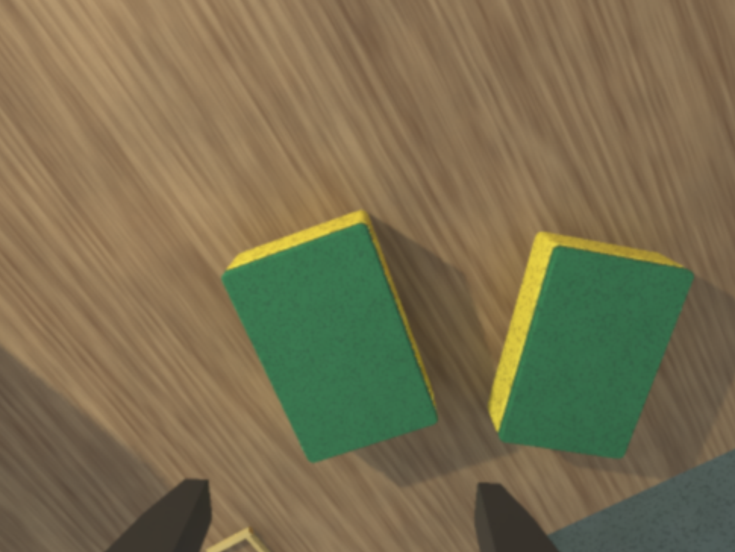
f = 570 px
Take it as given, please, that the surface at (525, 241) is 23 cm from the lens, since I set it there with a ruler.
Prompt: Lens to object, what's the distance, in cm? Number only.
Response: 23

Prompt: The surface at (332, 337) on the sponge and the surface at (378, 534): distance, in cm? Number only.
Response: 12.1

